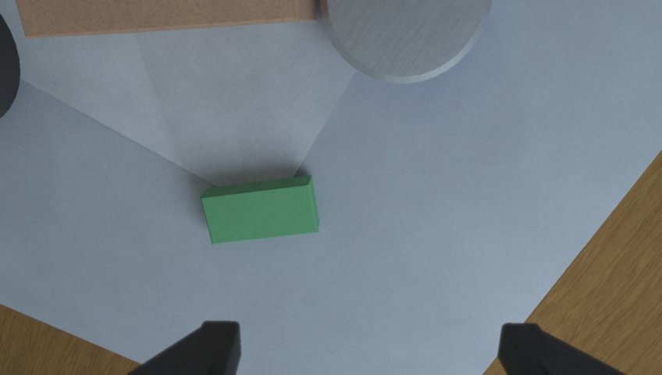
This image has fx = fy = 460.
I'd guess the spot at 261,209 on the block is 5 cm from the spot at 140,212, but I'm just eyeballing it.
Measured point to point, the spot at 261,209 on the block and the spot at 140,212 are 9 cm apart.
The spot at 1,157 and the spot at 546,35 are 34 cm apart.
